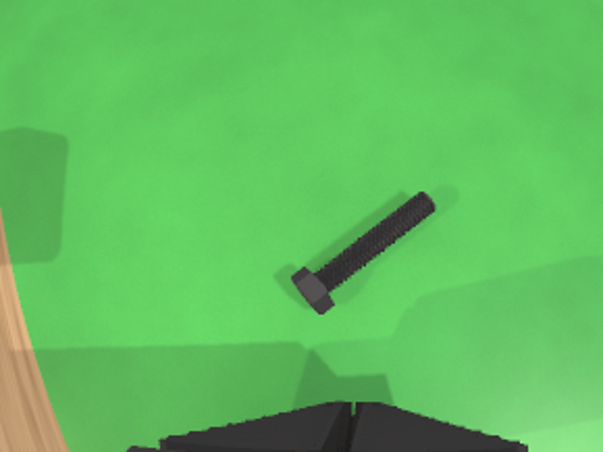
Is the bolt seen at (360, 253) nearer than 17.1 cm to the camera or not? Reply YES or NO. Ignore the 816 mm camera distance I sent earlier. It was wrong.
YES
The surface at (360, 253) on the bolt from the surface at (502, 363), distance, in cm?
5.7 cm
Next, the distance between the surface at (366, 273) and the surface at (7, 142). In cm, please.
14.7 cm
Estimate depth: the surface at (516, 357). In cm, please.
13.2 cm
